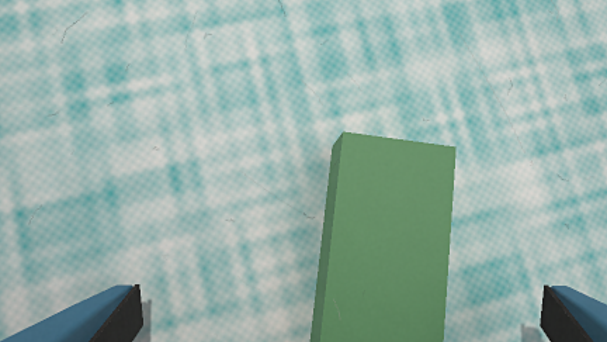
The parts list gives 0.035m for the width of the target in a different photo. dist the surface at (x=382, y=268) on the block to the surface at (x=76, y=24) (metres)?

Looks like 0.093 m.

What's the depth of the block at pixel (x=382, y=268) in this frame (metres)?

Around 0.1 m.

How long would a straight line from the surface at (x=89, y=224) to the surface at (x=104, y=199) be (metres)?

Roughly 0.006 m in a straight line.

